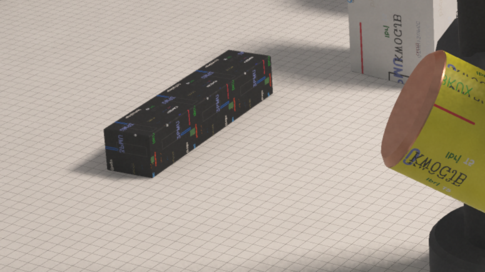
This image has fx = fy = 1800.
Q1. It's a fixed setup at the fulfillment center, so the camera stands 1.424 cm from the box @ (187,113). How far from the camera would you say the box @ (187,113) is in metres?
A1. That 1.424 cm doesn't fit this picture. I'd estimate 1.424 m.

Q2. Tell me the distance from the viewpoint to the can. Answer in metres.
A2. 0.999 m

